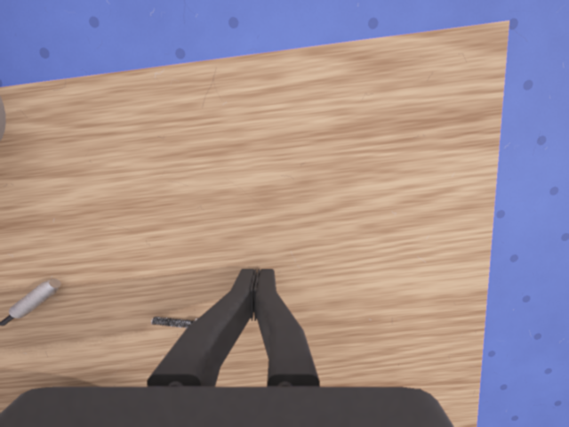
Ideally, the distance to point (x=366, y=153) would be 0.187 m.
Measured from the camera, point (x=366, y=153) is 0.159 m away.
